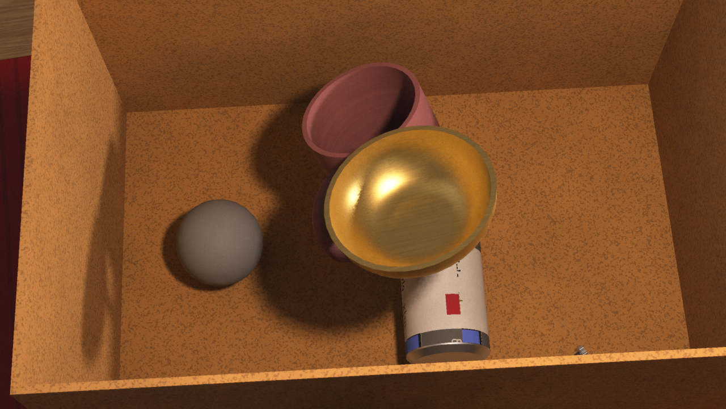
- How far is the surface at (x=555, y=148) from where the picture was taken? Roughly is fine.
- 33 inches
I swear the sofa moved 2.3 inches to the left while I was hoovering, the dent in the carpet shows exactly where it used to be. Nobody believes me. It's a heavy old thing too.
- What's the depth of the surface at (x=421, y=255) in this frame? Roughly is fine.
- 25 inches
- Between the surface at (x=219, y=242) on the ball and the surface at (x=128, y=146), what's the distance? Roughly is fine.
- 5 inches
